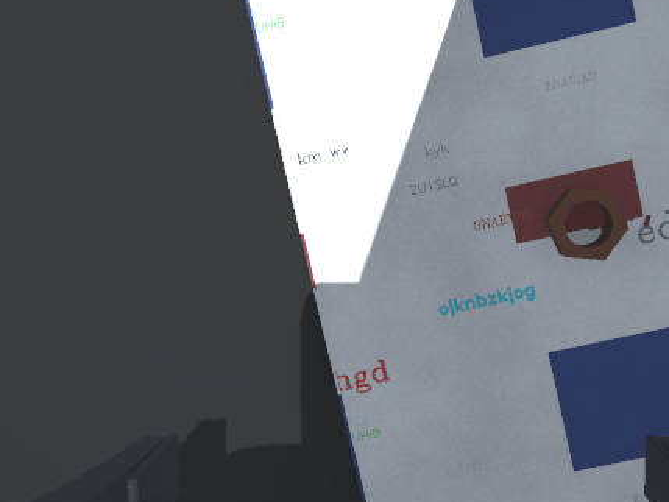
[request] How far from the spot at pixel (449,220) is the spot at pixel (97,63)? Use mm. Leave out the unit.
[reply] 100
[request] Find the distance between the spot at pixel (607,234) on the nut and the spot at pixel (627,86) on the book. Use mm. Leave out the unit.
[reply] 36
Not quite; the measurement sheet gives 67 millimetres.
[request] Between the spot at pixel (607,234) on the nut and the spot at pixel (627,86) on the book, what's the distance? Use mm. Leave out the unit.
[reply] 67
